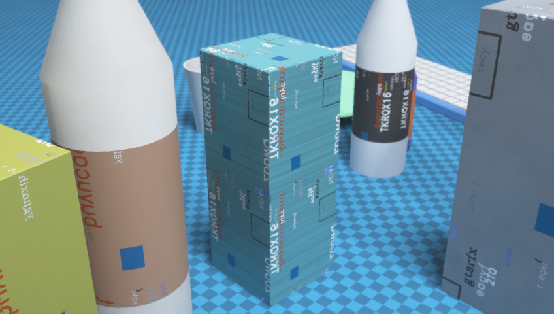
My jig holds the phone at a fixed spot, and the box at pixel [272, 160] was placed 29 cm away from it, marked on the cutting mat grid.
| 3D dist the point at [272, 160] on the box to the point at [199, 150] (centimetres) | 23.4 |
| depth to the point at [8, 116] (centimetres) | 58.7 |
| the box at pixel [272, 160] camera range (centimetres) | 29 |
